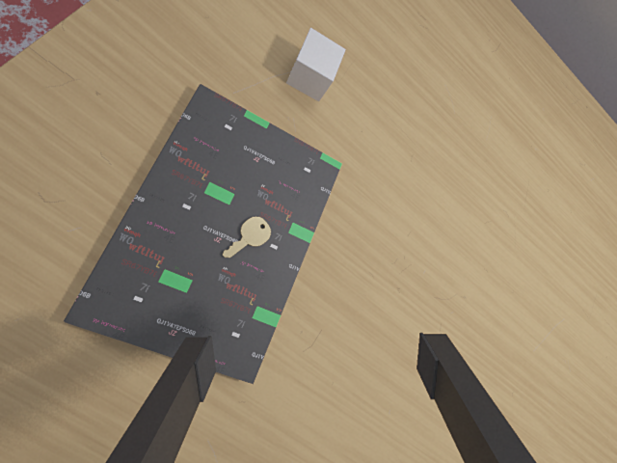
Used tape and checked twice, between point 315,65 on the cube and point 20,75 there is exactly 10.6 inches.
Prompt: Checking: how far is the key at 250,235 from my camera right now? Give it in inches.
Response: 11.8 inches

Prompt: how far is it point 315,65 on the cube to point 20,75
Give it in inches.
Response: 10.6 inches

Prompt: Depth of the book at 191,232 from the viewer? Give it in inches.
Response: 11.3 inches

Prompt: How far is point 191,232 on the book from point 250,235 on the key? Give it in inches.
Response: 2.1 inches

